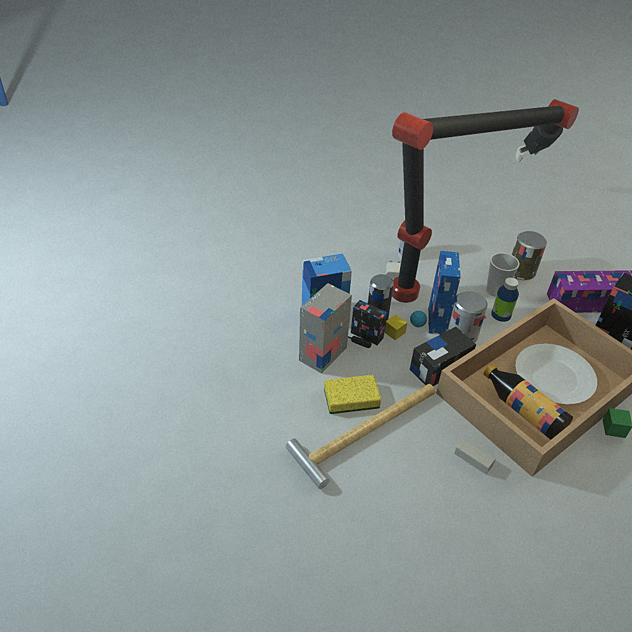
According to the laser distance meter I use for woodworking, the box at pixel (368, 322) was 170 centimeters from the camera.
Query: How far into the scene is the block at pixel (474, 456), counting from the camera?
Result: 145.9 centimeters
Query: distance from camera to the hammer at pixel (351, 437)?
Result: 148.5 centimeters
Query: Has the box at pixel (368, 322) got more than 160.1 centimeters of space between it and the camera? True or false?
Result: true
